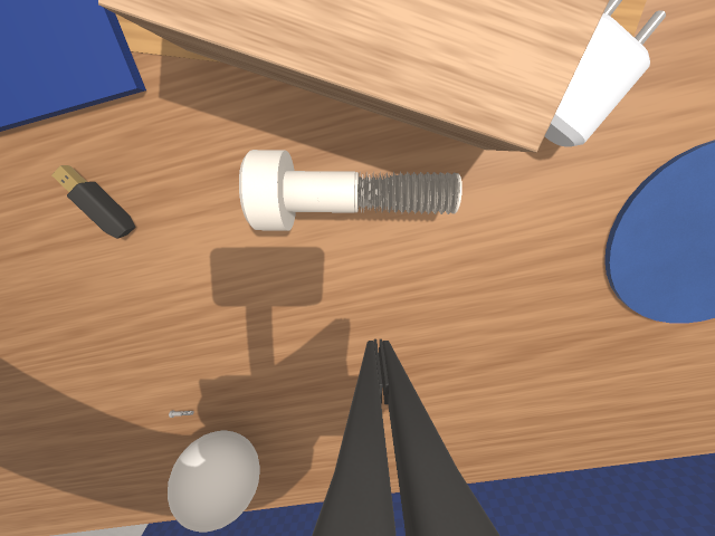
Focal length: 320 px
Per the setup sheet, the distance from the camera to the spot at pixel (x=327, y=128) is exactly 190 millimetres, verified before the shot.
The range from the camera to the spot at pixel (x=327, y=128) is 190 millimetres.
